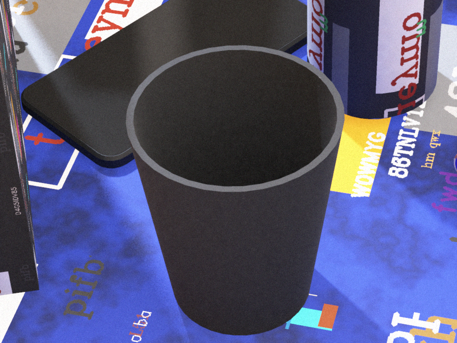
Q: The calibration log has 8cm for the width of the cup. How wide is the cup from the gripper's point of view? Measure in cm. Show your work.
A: Real span = 8.0 cm (given)
No estimate is needed, so the answer is 8.0 cm.
